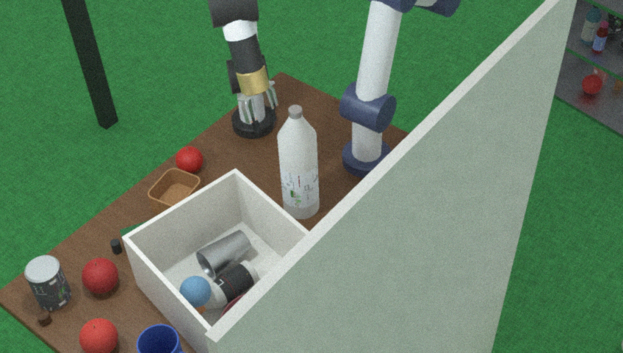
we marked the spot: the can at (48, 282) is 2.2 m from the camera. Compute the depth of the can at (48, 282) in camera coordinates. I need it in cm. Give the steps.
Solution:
Distance = 220.0 cm, as given
Answer: 220.0 cm
